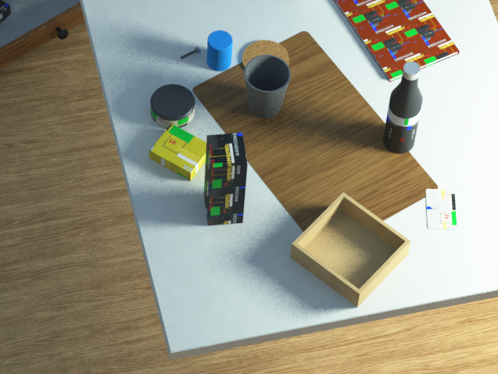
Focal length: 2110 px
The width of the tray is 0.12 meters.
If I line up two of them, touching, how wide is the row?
0.24 meters

